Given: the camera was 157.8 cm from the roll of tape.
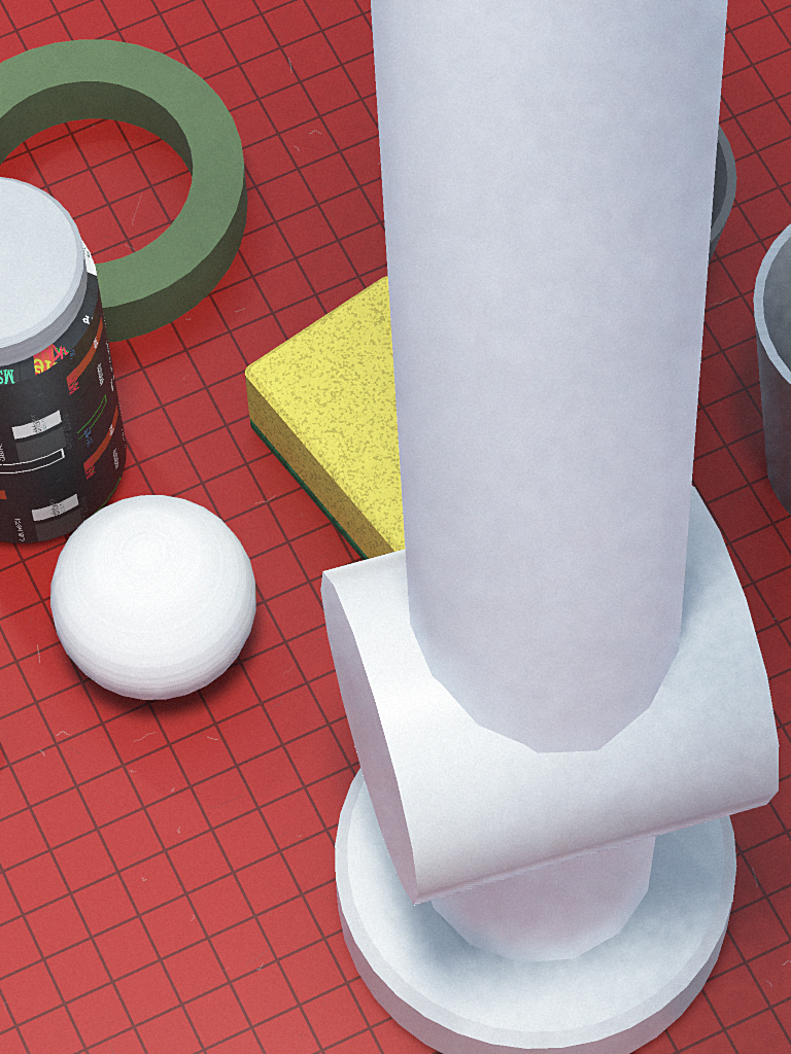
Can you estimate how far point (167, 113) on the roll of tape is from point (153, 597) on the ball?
27.6 cm
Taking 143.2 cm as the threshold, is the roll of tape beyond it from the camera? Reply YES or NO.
YES.
